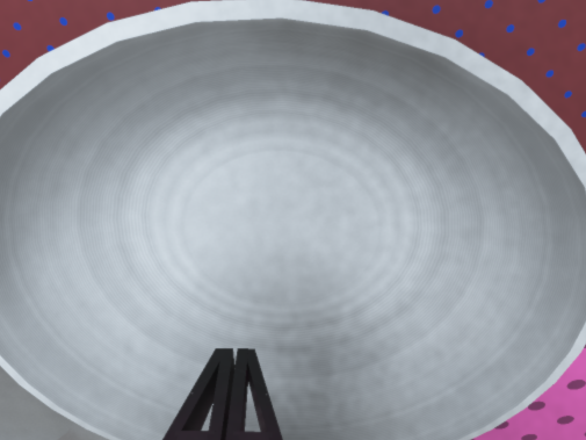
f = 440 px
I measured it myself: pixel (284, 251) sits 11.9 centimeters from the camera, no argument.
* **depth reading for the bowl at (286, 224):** 11.4 centimeters
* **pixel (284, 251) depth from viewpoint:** 11.9 centimeters
